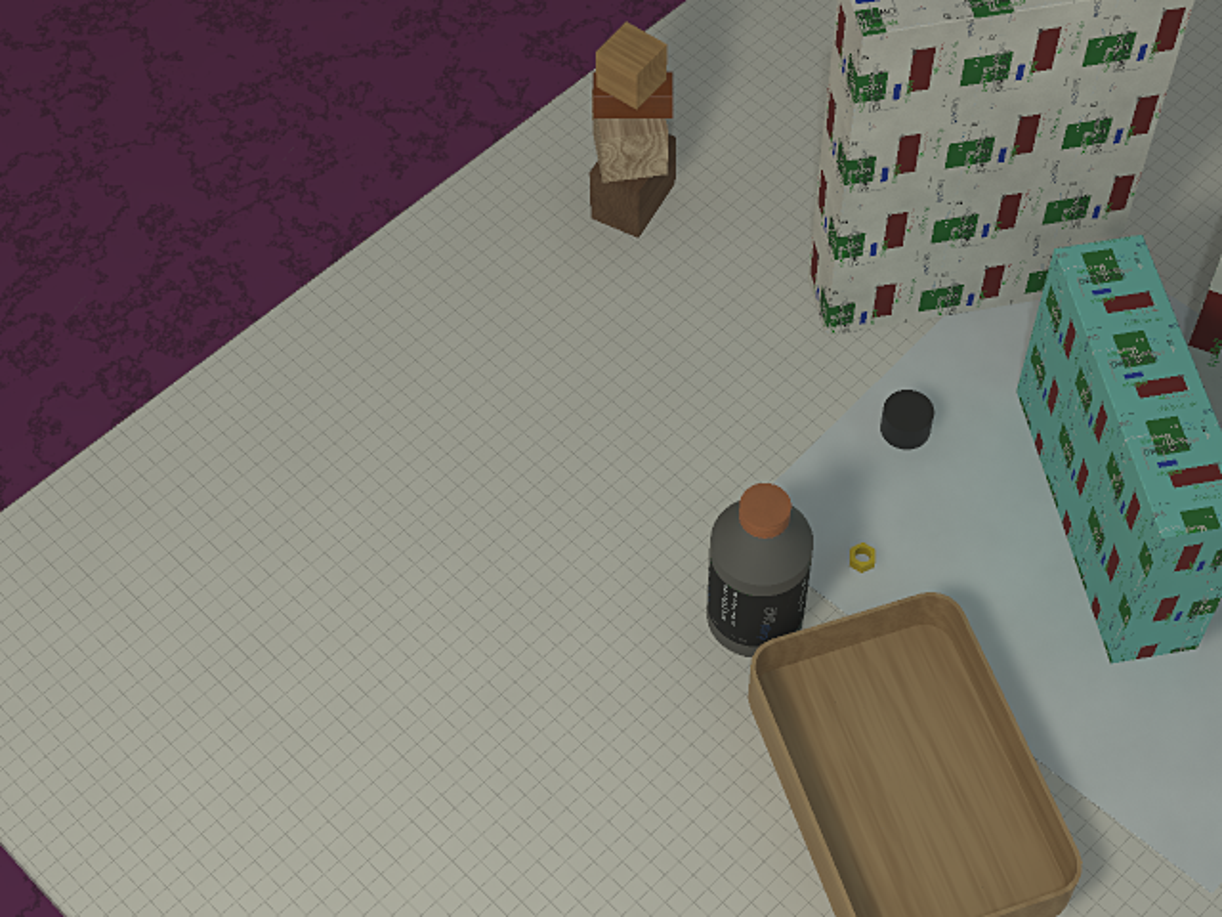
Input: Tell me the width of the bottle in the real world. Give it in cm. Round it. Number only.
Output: 6
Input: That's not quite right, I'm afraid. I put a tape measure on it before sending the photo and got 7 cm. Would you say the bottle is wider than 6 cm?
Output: Yep.
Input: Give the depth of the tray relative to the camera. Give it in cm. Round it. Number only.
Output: 153
